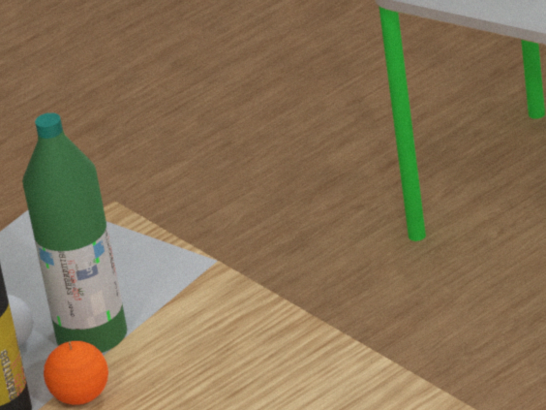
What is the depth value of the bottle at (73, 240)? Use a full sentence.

The distance between the lens and the bottle at (73, 240) is 3.68 metres.

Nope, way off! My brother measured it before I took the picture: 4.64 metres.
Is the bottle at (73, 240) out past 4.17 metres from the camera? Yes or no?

yes

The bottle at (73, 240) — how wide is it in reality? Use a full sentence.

Width-wise, the bottle at (73, 240) comes in at 0.11 metres.

